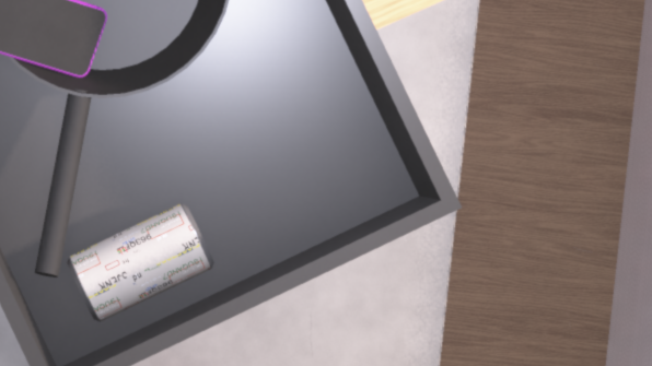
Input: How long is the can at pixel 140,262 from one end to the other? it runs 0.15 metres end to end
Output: It's 0.15 metres.
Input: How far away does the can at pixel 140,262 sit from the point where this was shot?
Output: It's 3.22 metres away.
